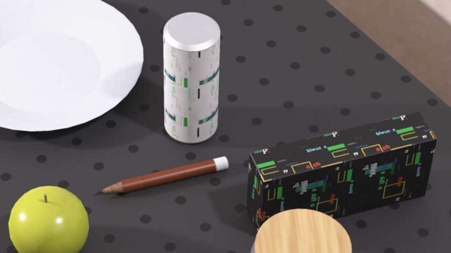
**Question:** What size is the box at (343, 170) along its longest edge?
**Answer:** Approx. 18 cm

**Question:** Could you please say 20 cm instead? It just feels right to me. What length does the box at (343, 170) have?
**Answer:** Approx. 18 cm

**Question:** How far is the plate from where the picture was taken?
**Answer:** Approx. 142 cm

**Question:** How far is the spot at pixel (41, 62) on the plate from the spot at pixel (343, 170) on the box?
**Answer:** Approx. 37 cm

